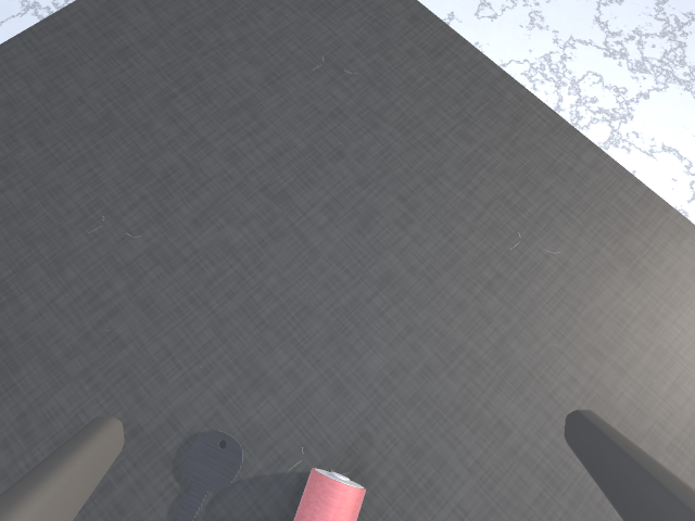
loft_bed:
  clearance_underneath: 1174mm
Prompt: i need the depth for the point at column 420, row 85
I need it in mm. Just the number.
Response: 301

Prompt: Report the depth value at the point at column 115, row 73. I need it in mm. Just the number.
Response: 294

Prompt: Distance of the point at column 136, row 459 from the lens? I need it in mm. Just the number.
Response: 225

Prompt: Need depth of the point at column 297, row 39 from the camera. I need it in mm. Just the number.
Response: 308

